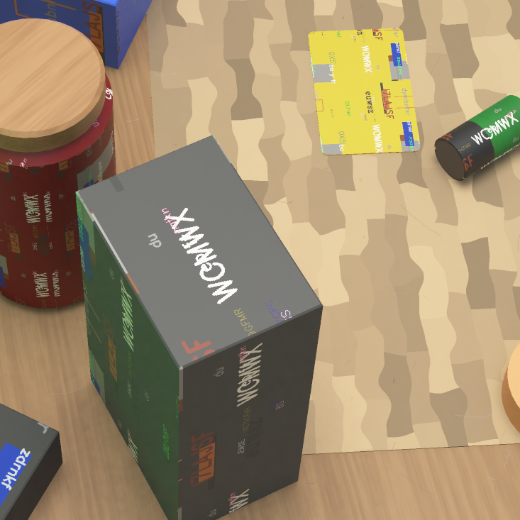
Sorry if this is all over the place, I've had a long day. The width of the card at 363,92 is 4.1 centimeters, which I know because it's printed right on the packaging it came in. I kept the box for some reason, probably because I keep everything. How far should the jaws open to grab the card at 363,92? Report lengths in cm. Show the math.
True span = 4.1 cm (given)
So the width is 4.1 cm.
